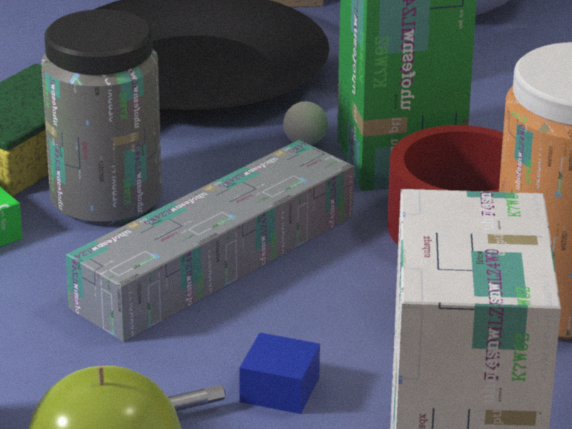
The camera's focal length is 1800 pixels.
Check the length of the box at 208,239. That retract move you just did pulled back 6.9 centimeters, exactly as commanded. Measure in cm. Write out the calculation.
Depth: about 107.3 cm
Edges: (71, 309), (353, 168)
Size in pixels = sqrt((353 - 71)^2 + (309 - 168)^2) = 315 px
True size = depth * size in pixels / focal length = 107.3 * 315 / 1800 = 18.8 cm
